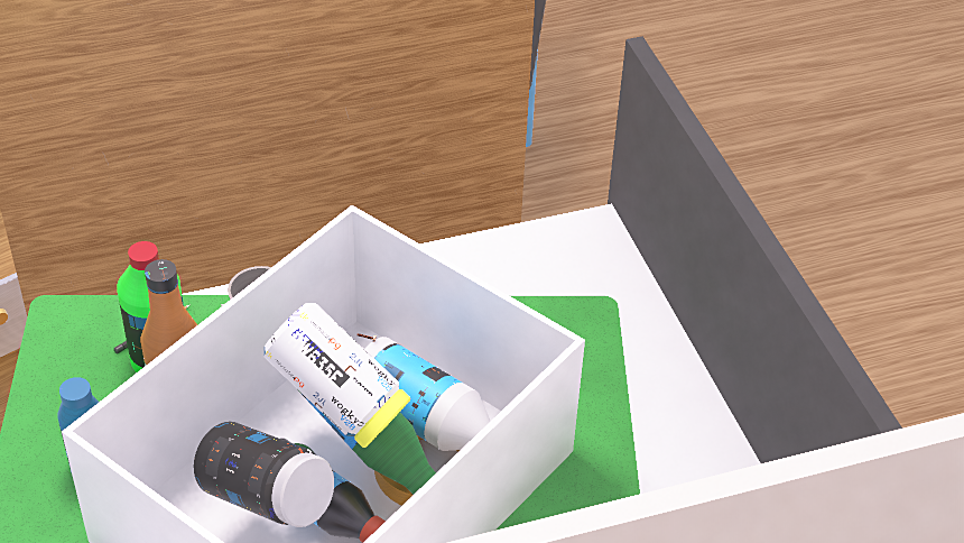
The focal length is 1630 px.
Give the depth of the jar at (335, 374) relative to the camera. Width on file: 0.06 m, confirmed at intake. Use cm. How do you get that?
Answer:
Physical size = 6.0 cm, as given
Edge pixels: (310, 400), (361, 346)
Apparent size = √((361 − 310)² + (400 − 346)²) = 74 px
Distance = focal length × physical size / apparent size = 1630 × 6.0 / 74 = 132.2 cm
